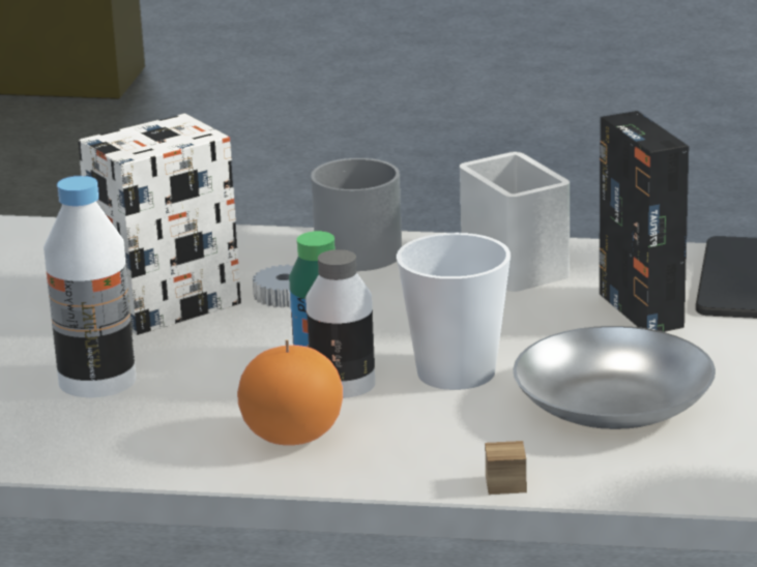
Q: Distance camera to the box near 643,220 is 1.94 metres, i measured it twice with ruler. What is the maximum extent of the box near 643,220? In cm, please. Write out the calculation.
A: Distance from the camera ≈ 194.0 cm (your figure)
Edges: (642, 327), (644, 116)
Apparent size = √((644 − 642)² + (327 − 116)²) = 211 px
Focal length ≈ 2310 px
Real size = distance from the camera × apparent size ÷ focal length = 194.0 × 211 ÷ 2310 = 17.7 cm
